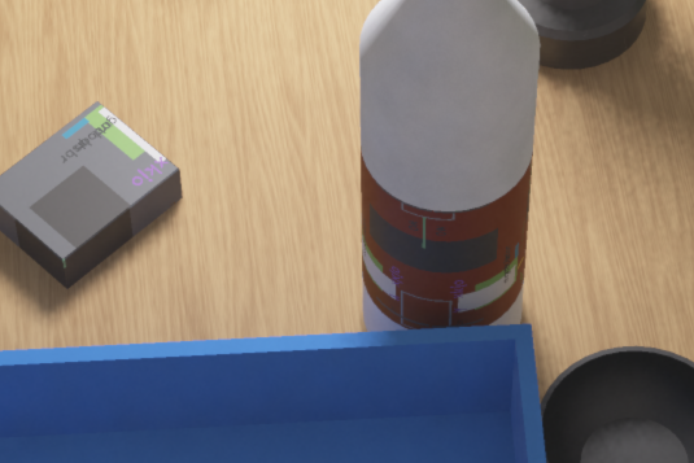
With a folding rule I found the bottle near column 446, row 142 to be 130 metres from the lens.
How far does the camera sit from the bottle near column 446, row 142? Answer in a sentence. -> I think there's been a mix-up: it looks like 1.4 metres, not 130 metres.
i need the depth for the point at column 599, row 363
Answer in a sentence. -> It's 1.54 metres away.
